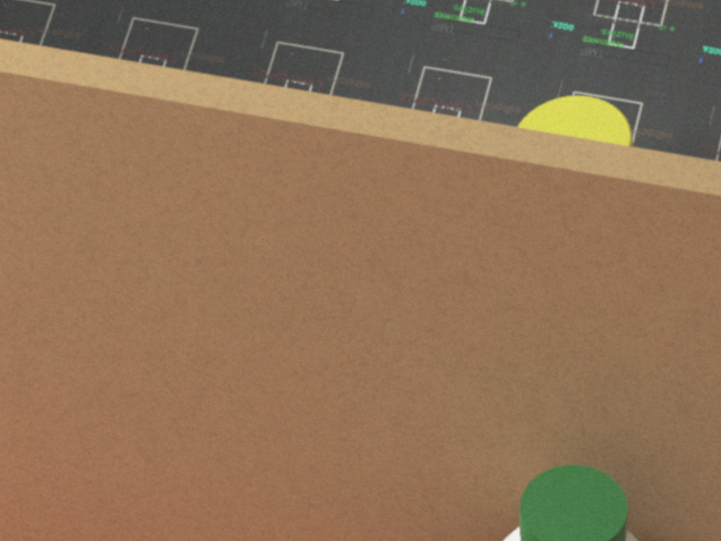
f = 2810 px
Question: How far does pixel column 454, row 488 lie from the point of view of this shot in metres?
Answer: The depth of pixel column 454, row 488 is 0.836 meters.

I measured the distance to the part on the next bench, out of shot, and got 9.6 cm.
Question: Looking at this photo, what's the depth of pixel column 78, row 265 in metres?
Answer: Measured from the camera, pixel column 78, row 265 is 0.808 meters away.

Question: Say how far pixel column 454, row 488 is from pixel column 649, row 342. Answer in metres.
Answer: The vector from pixel column 454, row 488 to pixel column 649, row 342 has a length of 0.099 meters.

